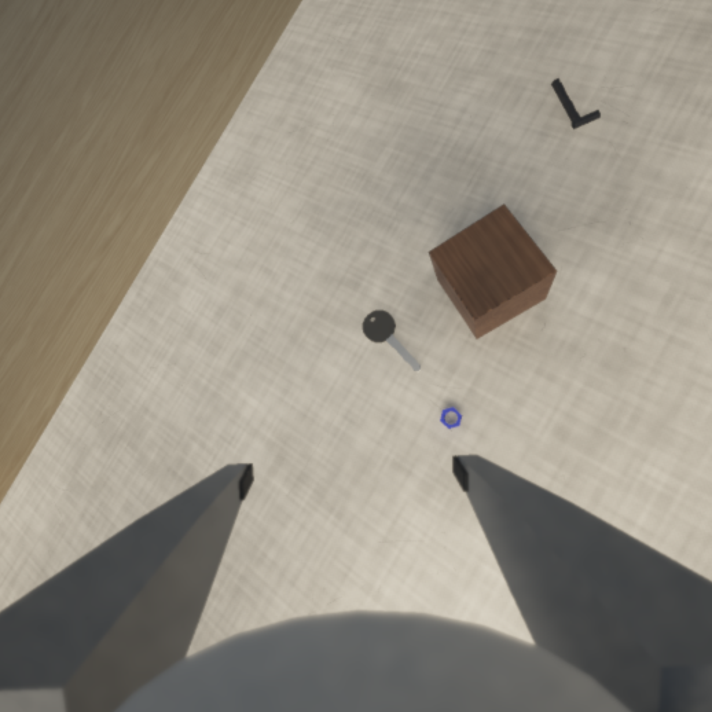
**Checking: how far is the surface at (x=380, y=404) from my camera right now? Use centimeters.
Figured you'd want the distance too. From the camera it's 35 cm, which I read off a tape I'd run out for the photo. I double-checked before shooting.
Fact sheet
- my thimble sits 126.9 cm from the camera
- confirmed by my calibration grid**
35 cm

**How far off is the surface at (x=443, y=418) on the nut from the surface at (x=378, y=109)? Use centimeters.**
29.5 cm

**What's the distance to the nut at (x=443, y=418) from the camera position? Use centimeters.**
32.6 cm

